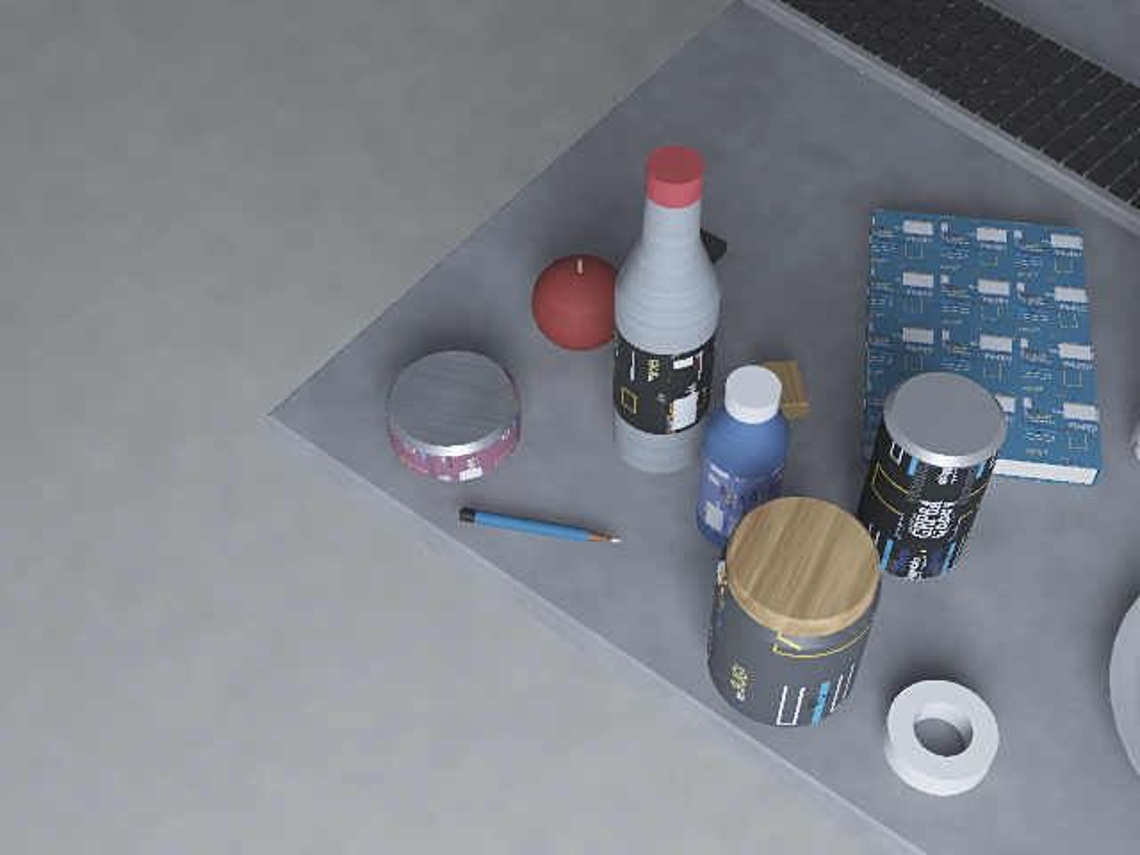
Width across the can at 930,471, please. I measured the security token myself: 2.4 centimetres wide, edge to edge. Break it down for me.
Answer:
Distance ≈ 79.2 cm
Endpoints: (872, 457), (982, 494)
Apparent size = √((982 - 872)² + (494 - 457)²) = 116 px
Focal length ≈ 1440 px
Actual size = distance · apparent size / focal length = 79.2 · 116 / 1440 = 6.4 cm
